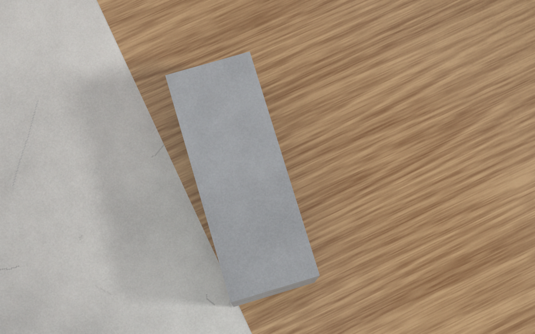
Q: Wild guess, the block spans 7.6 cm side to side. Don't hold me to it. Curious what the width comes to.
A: approx. 3.8 cm
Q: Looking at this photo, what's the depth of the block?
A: approx. 35.5 cm
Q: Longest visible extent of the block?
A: approx. 10.4 cm
